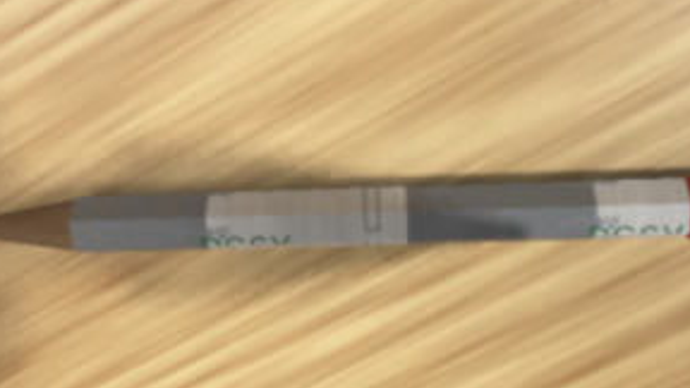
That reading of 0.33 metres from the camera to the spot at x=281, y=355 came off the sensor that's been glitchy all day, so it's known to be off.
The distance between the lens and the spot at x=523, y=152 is 0.16 metres.
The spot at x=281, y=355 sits 0.17 metres from the camera.
